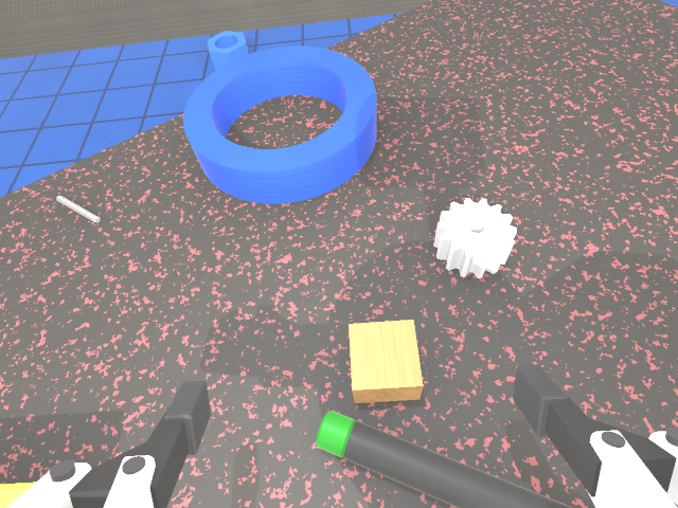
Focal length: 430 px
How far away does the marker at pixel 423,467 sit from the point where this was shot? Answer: ~0.141 m
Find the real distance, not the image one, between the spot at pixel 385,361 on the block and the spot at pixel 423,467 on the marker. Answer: ~0.036 m
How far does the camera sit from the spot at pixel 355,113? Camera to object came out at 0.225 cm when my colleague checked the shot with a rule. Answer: That 0.225 cm doesn't fit this picture. I'd estimate 0.225 m.
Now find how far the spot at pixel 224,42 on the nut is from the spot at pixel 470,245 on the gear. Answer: ~0.234 m
